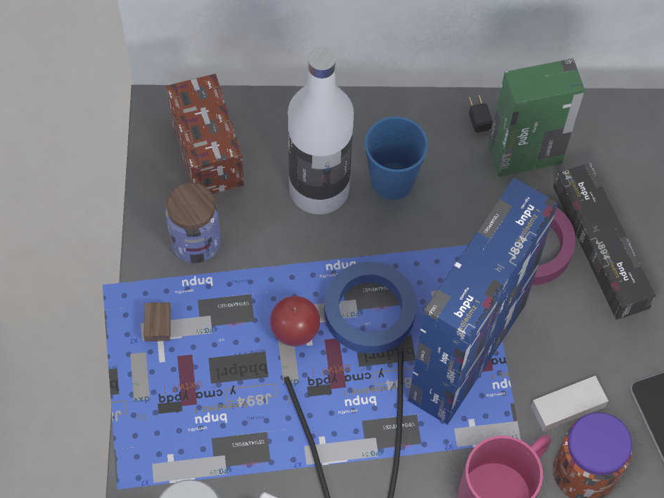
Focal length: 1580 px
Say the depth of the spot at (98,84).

About 3 meters from the camera.

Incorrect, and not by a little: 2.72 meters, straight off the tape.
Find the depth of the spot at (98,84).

You said it's 2.72 meters.

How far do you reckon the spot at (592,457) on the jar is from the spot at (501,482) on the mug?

I get 0.13 meters.

